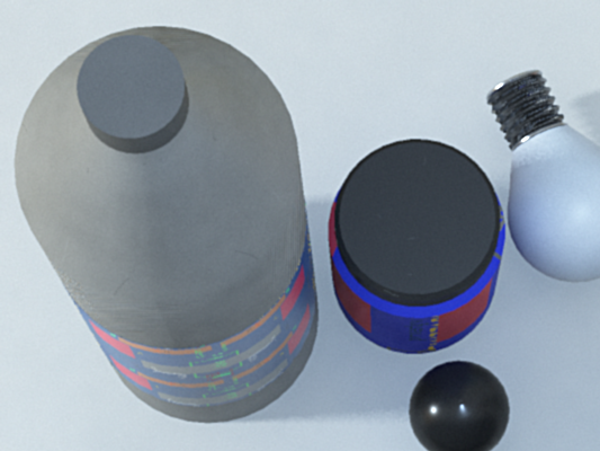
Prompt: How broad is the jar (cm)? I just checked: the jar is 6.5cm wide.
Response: 6.5cm

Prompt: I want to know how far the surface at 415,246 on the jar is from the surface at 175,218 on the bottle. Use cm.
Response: 18.5cm

